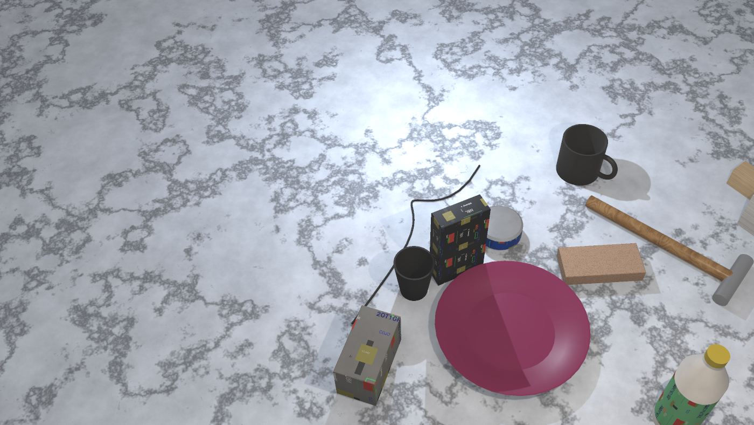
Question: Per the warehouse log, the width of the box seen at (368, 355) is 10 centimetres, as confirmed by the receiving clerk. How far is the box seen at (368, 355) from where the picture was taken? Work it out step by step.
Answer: Physical size ≈ 10.0 cm (from the question)
Edge pixels: (344, 345), (392, 363)
Apparent size = √((392 − 344)² + (363 − 345)²) = 51 px
Focal length ≈ 740 px
Depth = focal length × physical size / apparent size = 740 × 10.0 / 51 = 145.1 cm
